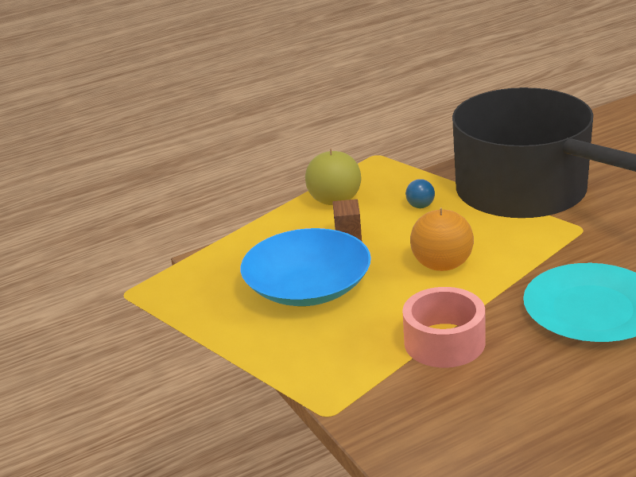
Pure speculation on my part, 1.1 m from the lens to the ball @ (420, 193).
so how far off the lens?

1.52 m

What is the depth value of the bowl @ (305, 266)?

1.43 m

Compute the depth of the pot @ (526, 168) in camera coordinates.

1.45 m

